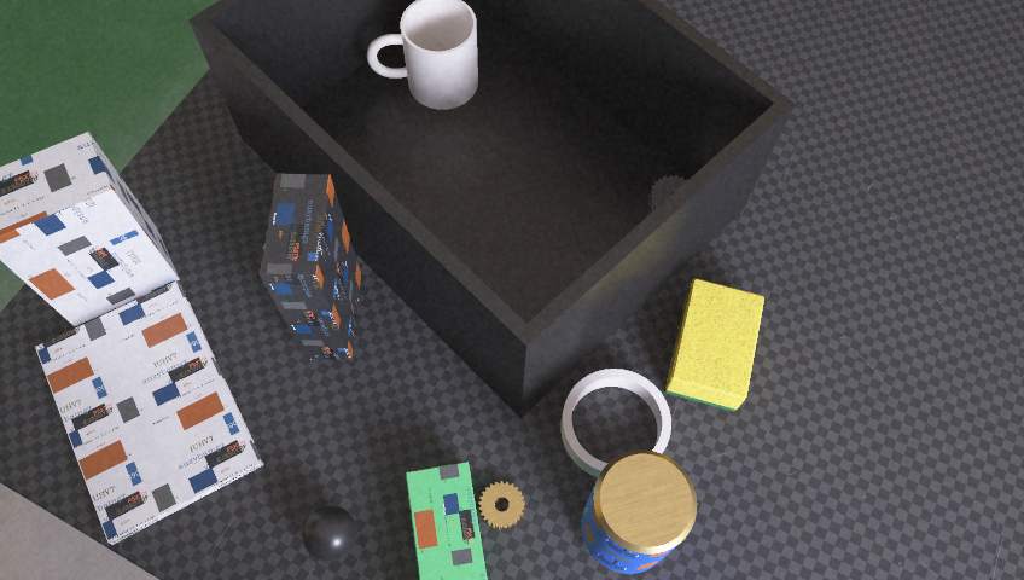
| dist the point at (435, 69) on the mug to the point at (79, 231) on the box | 0.35 metres. |
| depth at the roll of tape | 0.77 metres. |
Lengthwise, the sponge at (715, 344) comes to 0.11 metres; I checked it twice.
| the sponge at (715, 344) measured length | 0.11 metres. |
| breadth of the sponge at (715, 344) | 0.07 metres. |
